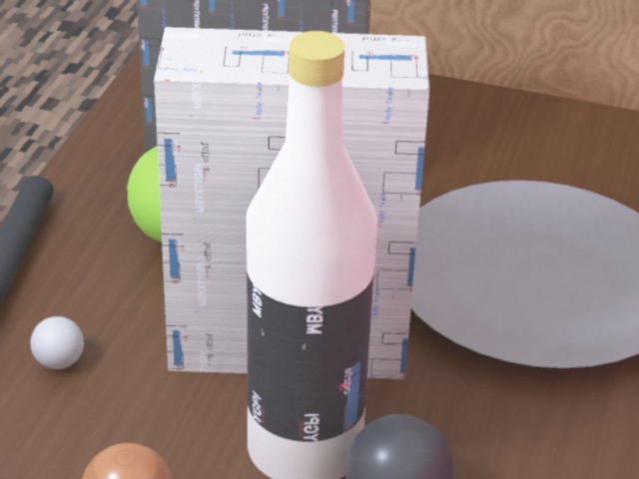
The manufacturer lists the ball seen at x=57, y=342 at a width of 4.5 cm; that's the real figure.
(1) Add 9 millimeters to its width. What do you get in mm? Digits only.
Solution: 54
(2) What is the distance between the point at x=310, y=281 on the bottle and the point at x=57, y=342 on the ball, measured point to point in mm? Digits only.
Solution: 309
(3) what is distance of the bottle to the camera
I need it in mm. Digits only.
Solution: 1090
